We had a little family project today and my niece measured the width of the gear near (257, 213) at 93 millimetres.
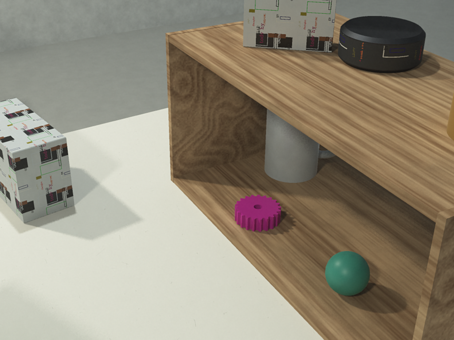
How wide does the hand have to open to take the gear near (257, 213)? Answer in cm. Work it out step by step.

Physical size ≈ 9.3 cm (given)
No estimate is needed, so the answer is 9.3 cm.
